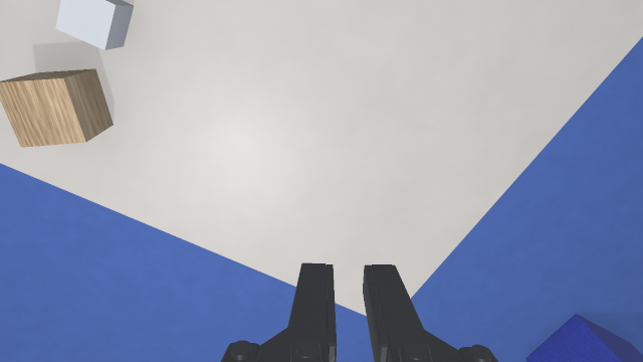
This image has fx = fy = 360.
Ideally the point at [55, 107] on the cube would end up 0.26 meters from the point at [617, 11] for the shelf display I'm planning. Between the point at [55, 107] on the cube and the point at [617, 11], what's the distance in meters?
about 0.46 meters
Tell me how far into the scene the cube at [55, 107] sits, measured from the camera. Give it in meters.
about 0.26 meters
